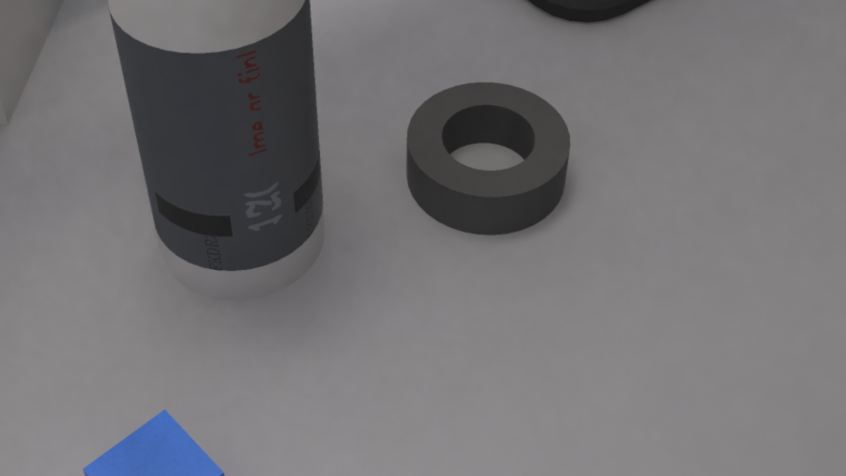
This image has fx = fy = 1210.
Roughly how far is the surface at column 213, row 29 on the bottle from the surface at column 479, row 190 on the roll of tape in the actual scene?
12.3 centimeters
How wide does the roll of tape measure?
5.4 centimeters
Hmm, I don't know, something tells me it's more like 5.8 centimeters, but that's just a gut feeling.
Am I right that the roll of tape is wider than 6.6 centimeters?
no
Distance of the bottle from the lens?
31.2 centimeters
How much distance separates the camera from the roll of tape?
39.8 centimeters
